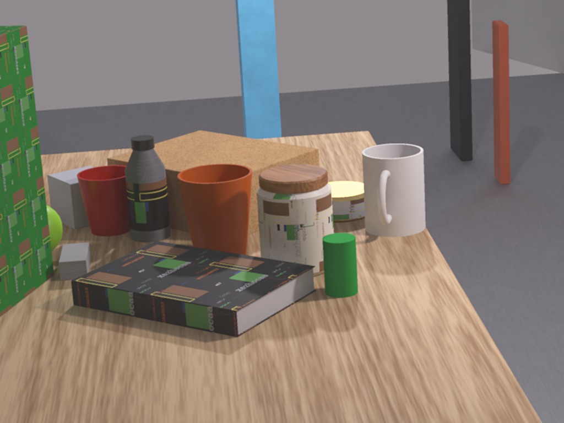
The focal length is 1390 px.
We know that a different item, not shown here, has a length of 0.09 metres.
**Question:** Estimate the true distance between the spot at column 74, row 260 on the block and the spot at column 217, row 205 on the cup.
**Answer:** roughly 0.18 metres

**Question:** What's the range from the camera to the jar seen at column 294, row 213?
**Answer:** roughly 1.6 metres

